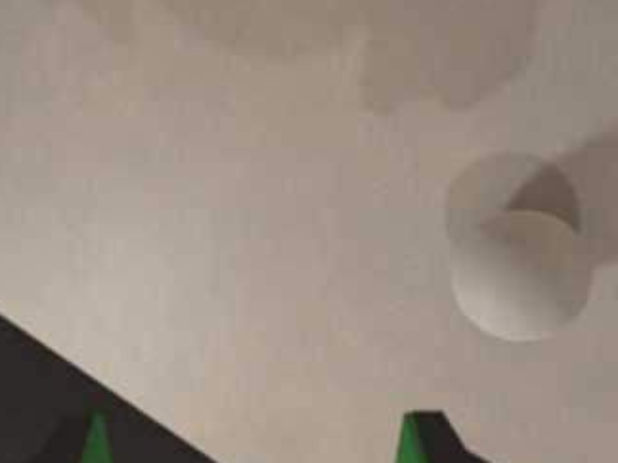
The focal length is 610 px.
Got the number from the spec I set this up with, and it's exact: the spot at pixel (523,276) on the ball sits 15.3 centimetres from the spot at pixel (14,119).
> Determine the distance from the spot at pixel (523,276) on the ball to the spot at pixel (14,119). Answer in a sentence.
The answer is 15.3 centimetres.
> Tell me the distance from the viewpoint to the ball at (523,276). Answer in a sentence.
That's 13.3 centimetres.
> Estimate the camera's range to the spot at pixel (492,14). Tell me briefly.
Depth: 13.9 centimetres.
